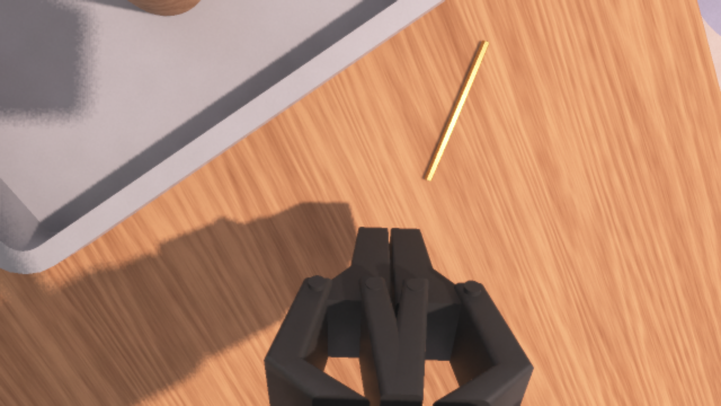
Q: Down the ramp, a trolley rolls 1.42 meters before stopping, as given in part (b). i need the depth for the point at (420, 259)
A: 0.13 meters
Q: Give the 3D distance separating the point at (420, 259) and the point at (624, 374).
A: 0.14 meters
